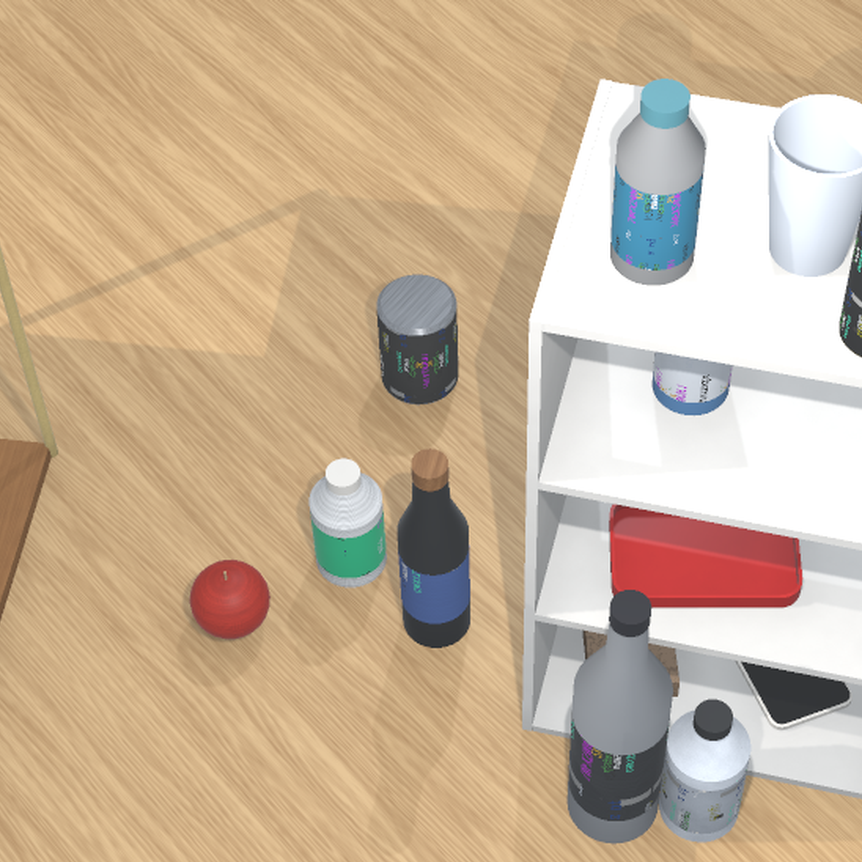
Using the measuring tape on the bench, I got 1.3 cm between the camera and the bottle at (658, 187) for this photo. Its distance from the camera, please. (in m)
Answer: That 1.3 cm doesn't fit this picture. I'd estimate 1.3 meters.
